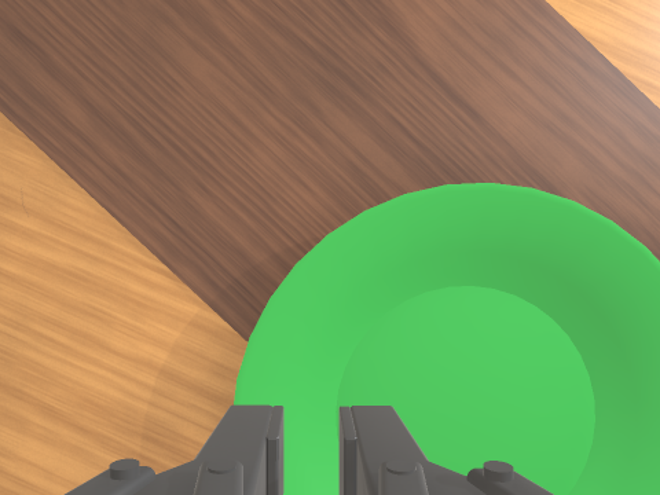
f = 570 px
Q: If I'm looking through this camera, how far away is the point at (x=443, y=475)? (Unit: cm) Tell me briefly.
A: Depth: 9.4 cm.
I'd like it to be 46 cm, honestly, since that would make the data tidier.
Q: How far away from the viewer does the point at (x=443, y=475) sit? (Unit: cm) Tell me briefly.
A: Approximately 9.4 cm.
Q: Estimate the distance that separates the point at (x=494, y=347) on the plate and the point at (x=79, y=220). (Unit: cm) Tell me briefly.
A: My estimate is 19.3 cm.
